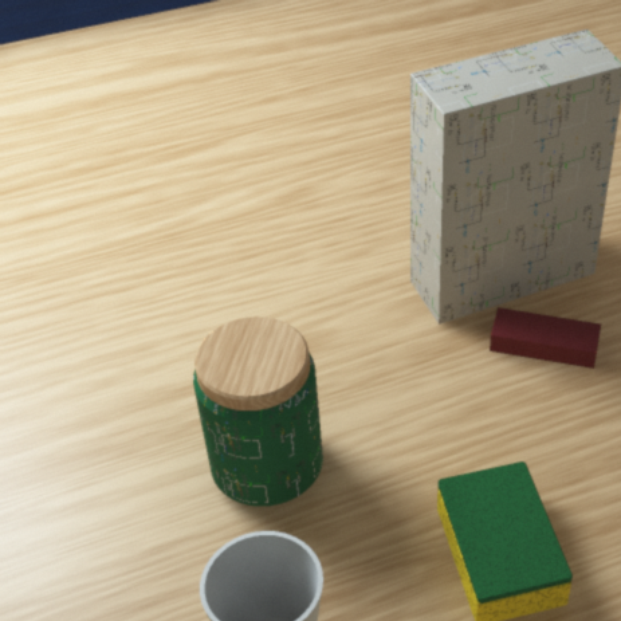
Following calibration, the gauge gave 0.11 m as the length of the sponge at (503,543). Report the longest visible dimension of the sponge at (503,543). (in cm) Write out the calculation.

True size = 11.0 cm (as stated)
Answer: 11.0 cm
